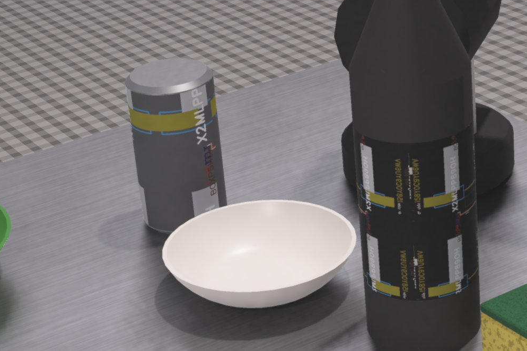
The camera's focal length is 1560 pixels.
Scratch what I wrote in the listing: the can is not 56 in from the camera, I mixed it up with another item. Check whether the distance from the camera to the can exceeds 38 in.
Yep
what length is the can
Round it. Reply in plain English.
Along its longest axis, the can measures 5 in.
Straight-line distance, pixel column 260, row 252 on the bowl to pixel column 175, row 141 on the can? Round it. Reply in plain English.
Taking depth into account, pixel column 260, row 252 on the bowl and pixel column 175, row 141 on the can are 4 in apart.
